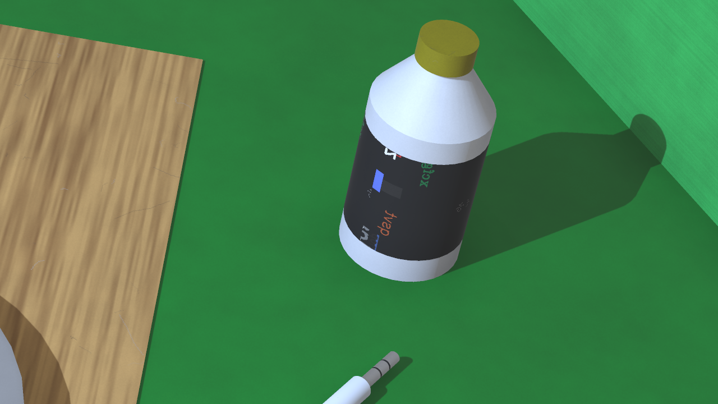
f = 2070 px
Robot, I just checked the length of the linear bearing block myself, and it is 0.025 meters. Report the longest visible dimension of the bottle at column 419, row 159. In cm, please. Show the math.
Distance from the camera ≈ 105.0 cm
Edges: (386, 278), (454, 21)
Apparent size = √((454 − 386)² + (278 − 21)²) = 266 px
Actual size = distance from the camera × apparent size / focal length = 105.0 × 266 / 2070 = 13.5 cm
